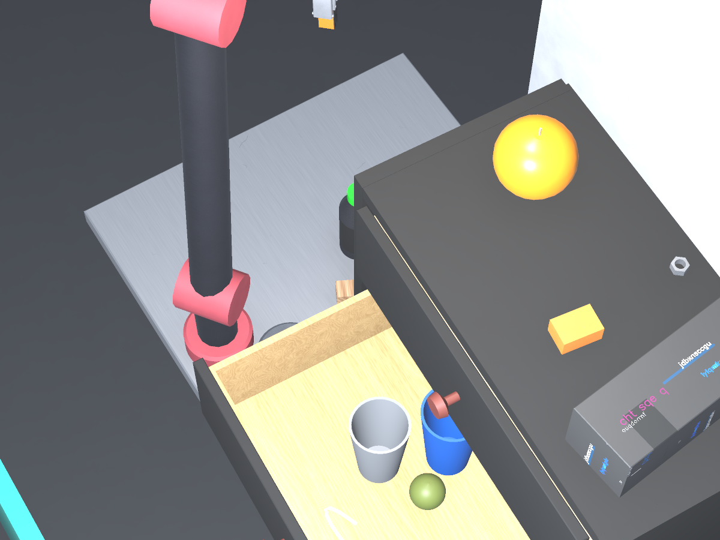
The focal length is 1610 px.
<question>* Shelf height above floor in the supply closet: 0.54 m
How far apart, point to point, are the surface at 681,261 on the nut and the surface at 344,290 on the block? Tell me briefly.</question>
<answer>~0.59 m</answer>
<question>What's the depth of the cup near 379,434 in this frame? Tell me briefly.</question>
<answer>I'd estimate 1.77 m.</answer>
